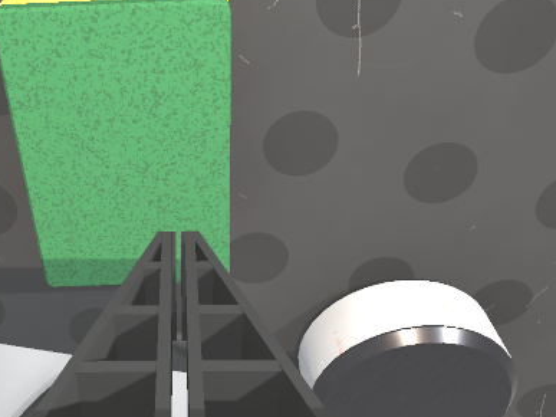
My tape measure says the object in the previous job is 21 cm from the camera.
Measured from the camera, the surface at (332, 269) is 26.8 cm away.
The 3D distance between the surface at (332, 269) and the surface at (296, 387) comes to 18.3 cm.
